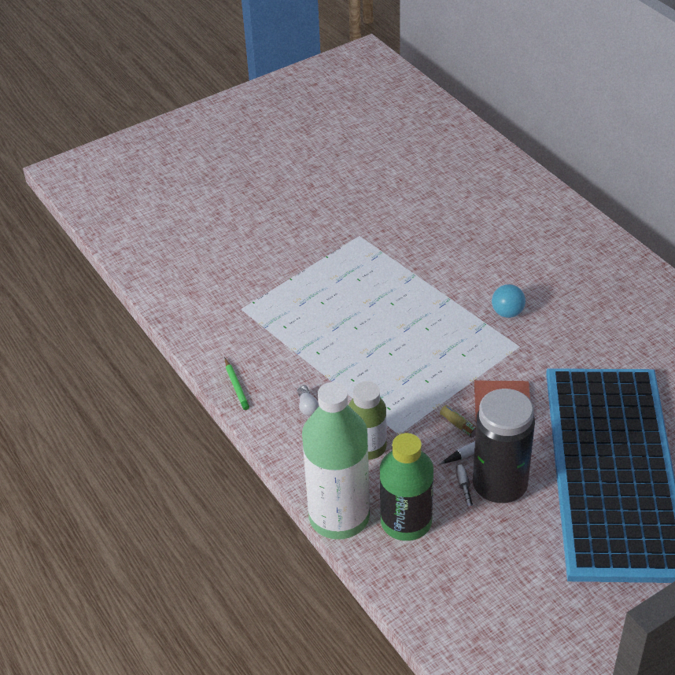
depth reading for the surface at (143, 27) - 3.63 metres
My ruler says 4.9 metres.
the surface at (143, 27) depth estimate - 4.9 metres
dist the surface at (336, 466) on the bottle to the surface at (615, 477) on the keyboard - 0.45 metres
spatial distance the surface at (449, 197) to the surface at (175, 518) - 1.24 metres
